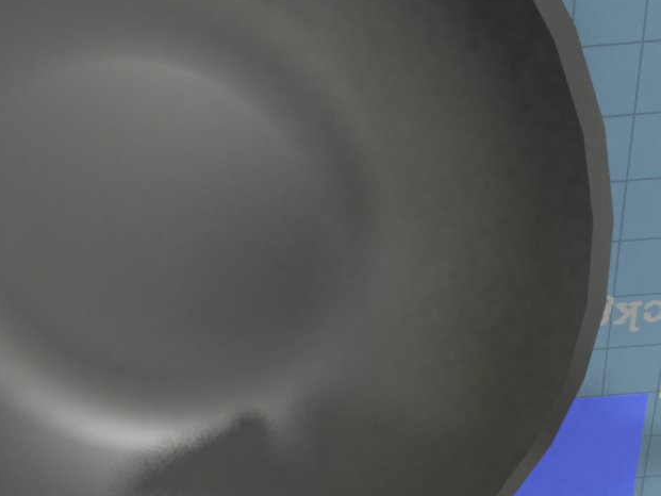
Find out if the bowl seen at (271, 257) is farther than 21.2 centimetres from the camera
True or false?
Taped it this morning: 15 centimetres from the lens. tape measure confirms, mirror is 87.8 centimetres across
False.
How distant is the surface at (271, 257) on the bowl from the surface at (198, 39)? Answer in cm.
5.3 centimetres.
